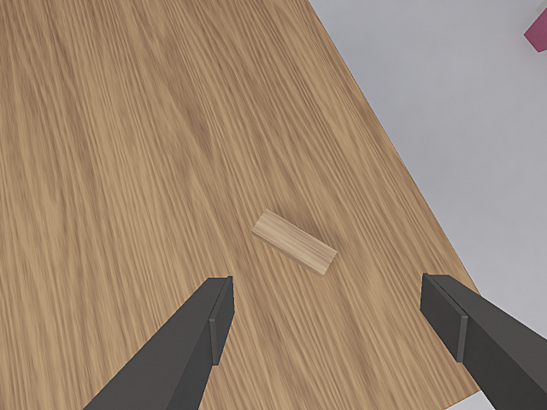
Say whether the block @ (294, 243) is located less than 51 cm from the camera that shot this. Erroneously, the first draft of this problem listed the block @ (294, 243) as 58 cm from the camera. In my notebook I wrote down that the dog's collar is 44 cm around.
yes
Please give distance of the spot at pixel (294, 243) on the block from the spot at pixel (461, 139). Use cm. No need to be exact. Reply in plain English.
Approximately 135 cm.
